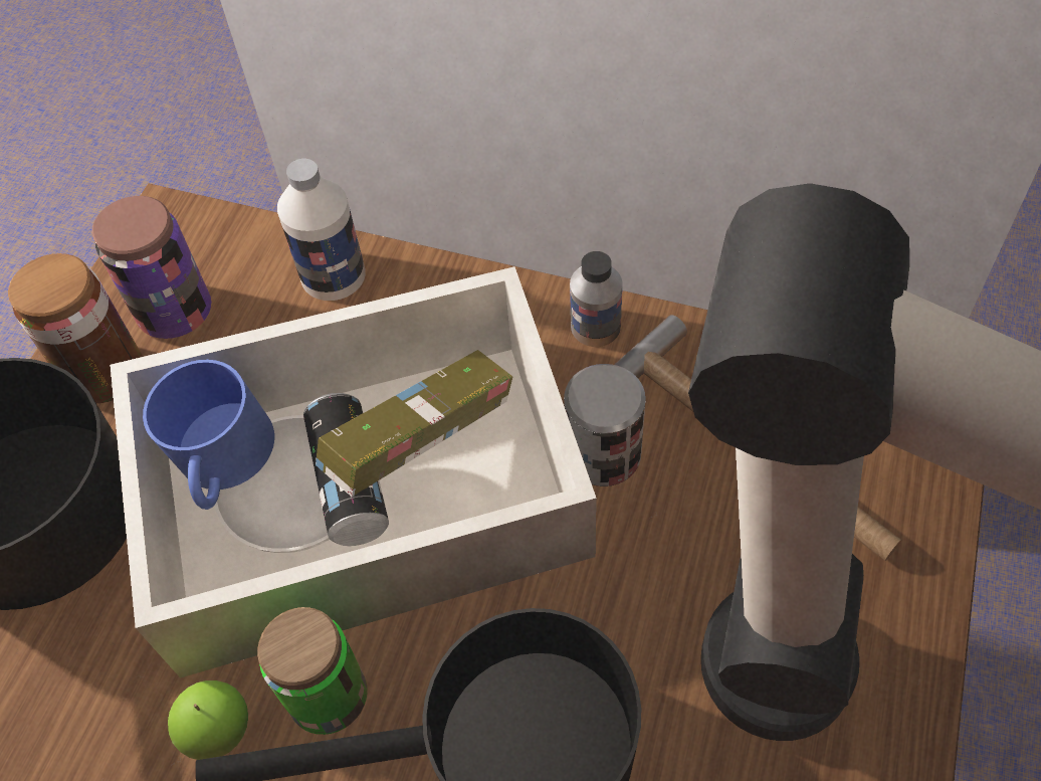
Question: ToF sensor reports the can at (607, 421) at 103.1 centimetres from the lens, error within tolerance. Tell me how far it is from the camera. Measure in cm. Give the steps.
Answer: Distance = 103.1 cm (your figure)
So the depth is 103.1 cm.
